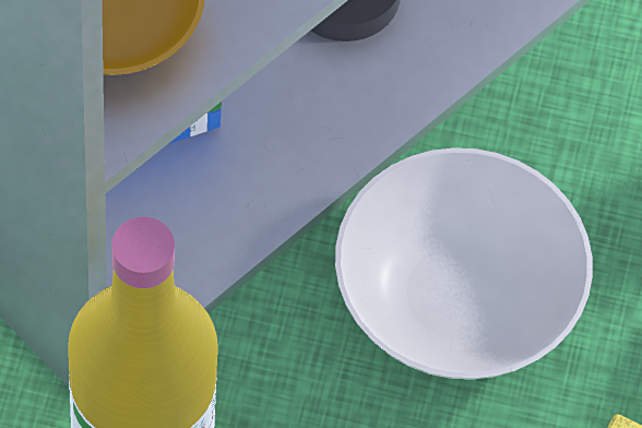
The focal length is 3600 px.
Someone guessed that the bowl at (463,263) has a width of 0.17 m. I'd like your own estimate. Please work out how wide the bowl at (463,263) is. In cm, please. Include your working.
Depth: about 201.0 cm
Edge pixels: (376, 176), (550, 349)
Span in the image = sqrt((550 - 376)^2 + (349 - 176)^2) = 245 px
Real span = depth * span in the image / focal length = 201.0 * 245 / 3600 = 13.7 cm
